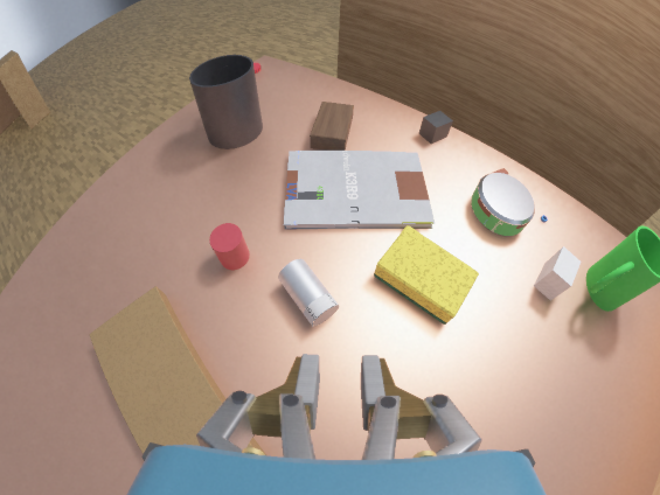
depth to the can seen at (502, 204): 36cm
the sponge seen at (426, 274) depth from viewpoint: 32cm
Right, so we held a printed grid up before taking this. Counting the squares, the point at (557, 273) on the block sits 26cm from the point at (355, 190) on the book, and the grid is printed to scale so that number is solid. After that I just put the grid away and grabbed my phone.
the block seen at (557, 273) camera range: 30cm
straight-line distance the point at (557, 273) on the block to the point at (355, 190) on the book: 26cm
